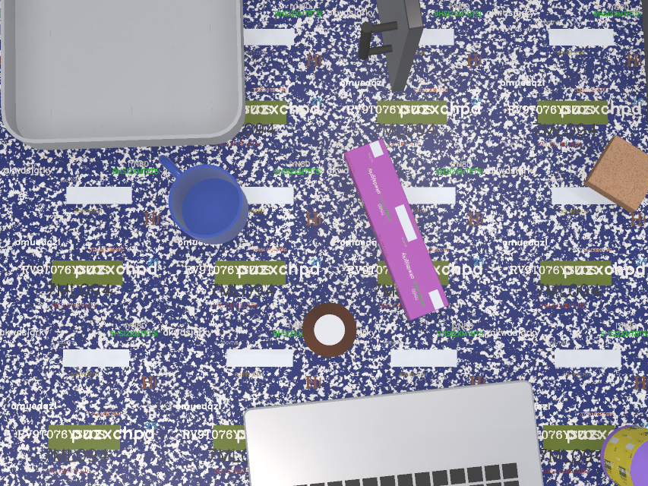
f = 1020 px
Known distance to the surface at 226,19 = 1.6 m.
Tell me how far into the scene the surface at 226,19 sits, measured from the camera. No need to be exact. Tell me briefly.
Relative to the camera, the surface at 226,19 sits at a depth of 1.6 m.
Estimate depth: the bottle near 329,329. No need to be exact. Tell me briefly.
The z-distance from the camera to the bottle near 329,329 is 1.37 m.
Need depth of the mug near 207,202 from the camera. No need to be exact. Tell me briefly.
The distance from the camera to the mug near 207,202 is 1.57 m.
